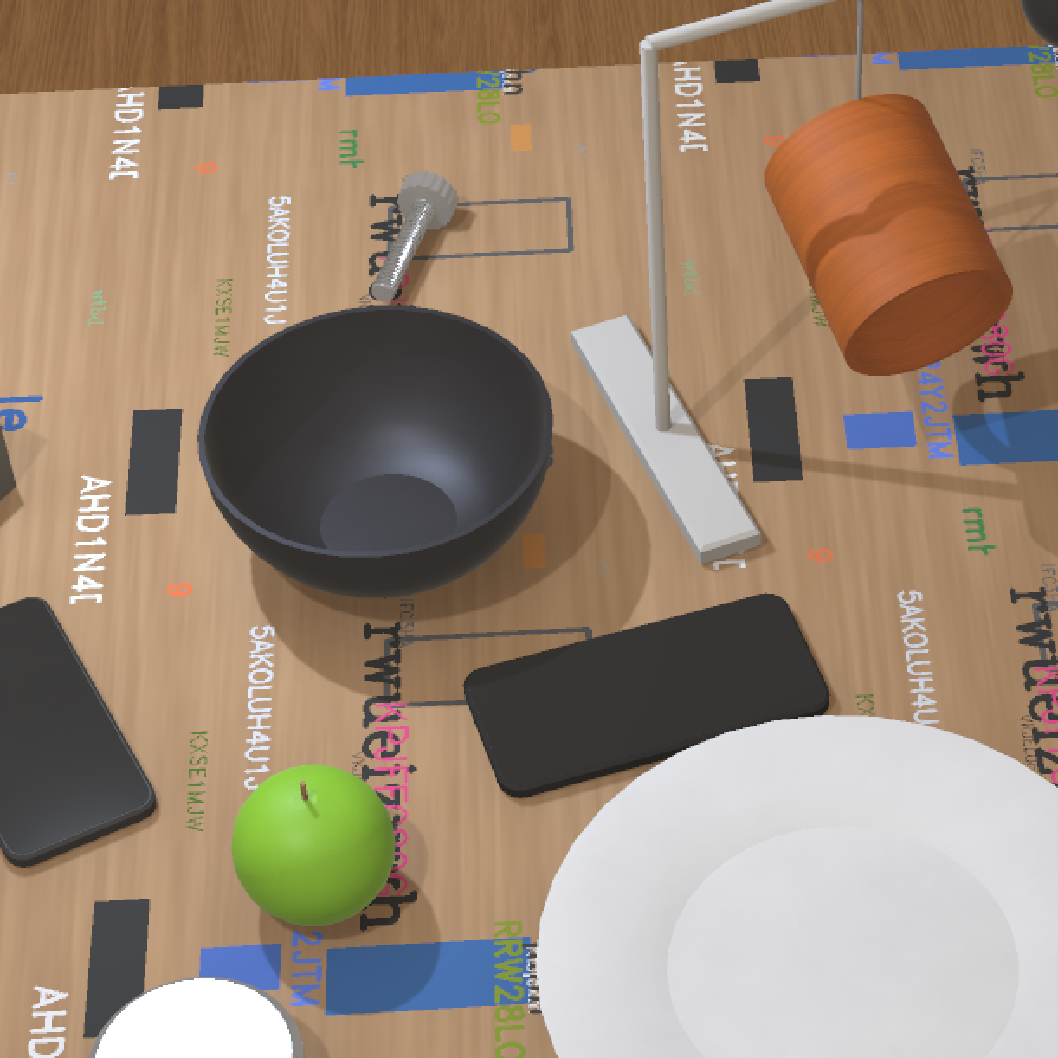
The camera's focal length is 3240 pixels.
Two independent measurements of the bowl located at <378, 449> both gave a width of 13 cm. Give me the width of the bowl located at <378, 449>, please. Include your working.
True size = 13.0 cm (given)
So the width is 13.0 cm.
